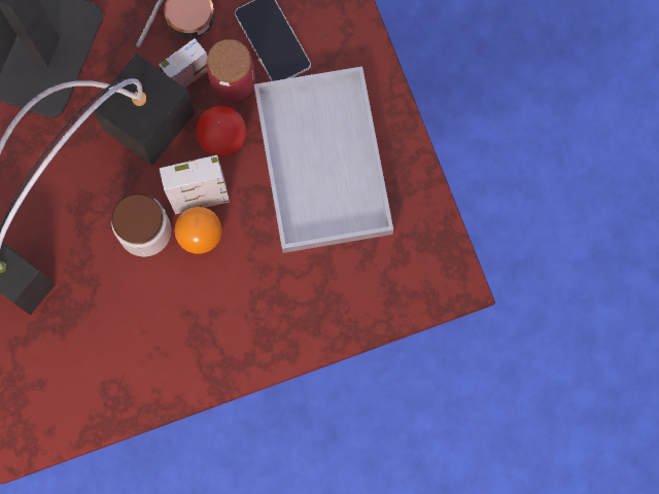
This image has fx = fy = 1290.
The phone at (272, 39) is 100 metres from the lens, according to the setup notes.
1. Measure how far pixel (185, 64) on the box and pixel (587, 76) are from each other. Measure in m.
1.16 metres
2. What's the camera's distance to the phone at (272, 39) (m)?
Roughly 2.24 metres. The 100 metres figure must have the wrong number or unit.
